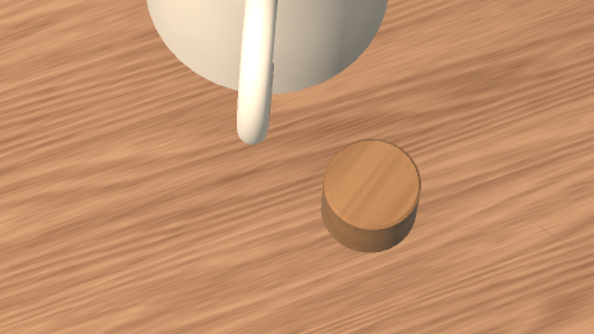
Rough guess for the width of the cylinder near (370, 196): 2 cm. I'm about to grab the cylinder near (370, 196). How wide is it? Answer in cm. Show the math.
Depth ≈ 99.8 cm
Edge pixels: (323, 188), (418, 203)
Size in pixels = sqrt((418 - 323)^2 + (203 - 188)^2) = 96 px
Focal length ≈ 3110 px
Real size = depth * size in pixels / focal length = 99.8 * 96 / 3110 = 3.1 cm
